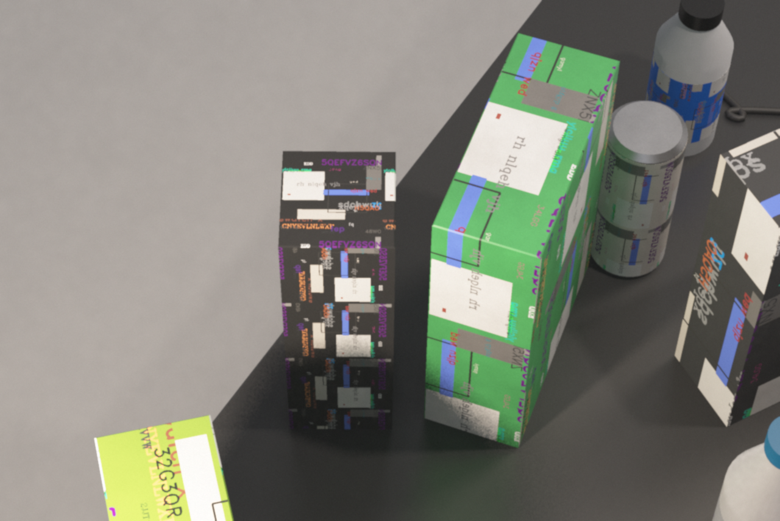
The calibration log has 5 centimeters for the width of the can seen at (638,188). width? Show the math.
Actual span = 5.0 cm (given)
No estimate is needed, so the answer is 5.0 cm.
